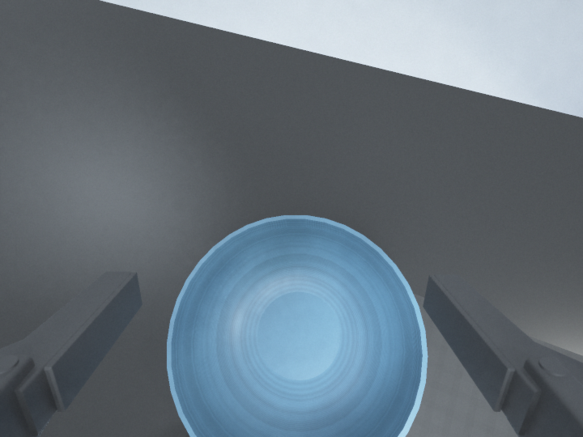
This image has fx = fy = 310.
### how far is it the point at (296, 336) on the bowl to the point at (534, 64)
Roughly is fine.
139 cm

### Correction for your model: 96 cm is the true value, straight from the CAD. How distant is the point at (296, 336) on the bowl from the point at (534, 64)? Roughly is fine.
96 cm

